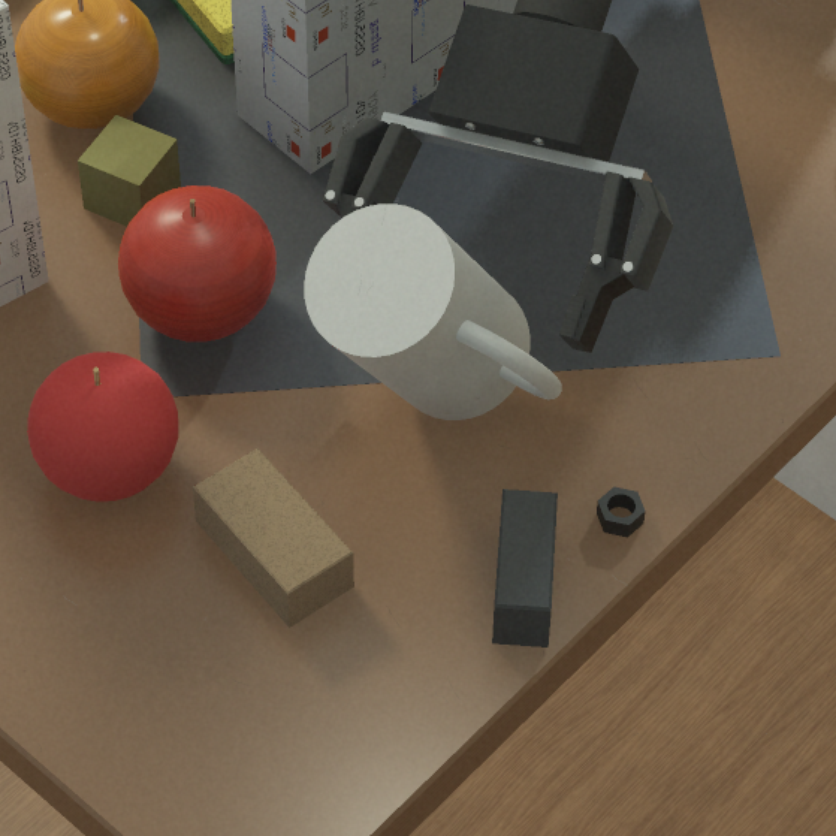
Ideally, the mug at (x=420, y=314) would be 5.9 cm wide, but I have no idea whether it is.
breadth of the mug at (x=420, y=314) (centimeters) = 6.6
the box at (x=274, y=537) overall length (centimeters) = 7.7
